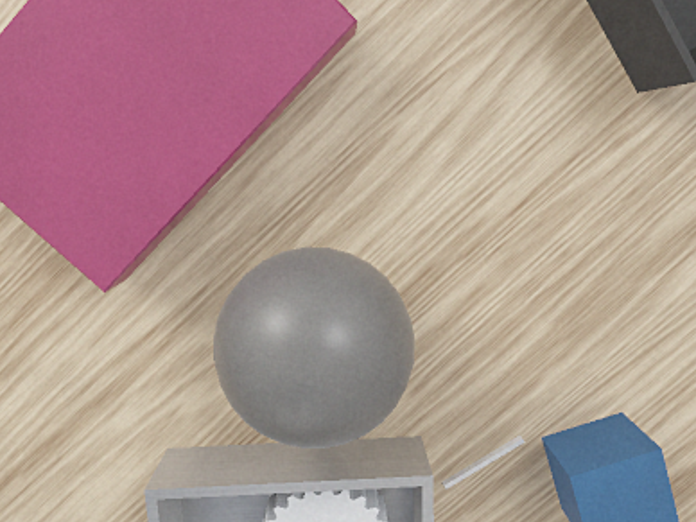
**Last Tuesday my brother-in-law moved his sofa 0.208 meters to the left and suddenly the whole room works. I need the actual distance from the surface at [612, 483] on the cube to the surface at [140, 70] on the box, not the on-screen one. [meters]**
They're about 0.222 meters apart.

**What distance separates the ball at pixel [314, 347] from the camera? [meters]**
It's about 0.198 meters away.

